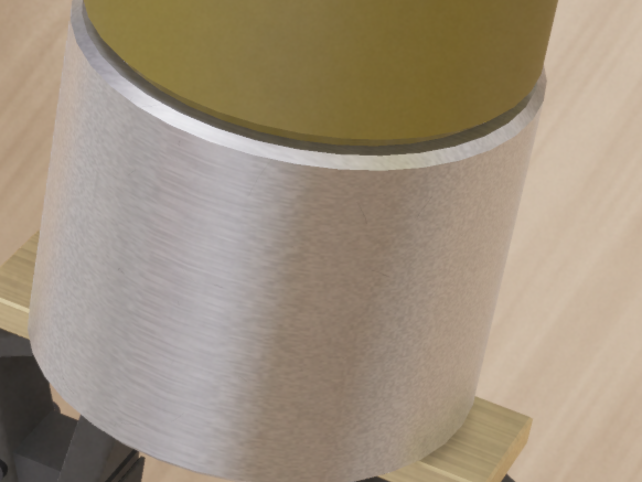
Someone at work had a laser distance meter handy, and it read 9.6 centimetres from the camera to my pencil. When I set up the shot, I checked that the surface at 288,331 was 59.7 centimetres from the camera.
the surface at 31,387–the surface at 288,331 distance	10.9 centimetres
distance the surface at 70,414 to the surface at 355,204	30.4 centimetres
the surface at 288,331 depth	59.7 centimetres
